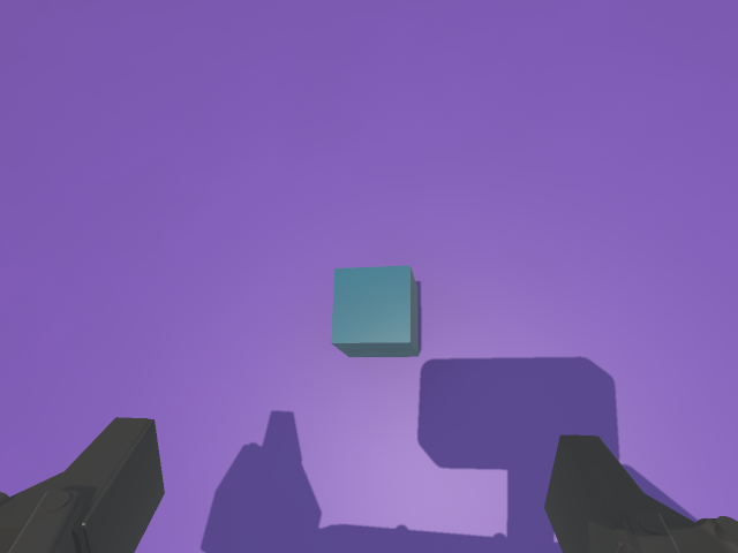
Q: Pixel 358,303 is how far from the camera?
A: It's roughly 7.4in from the lens.
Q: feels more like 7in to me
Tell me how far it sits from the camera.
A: Maybe 7.4in.
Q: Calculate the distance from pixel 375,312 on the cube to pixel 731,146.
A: Around 6.7in.
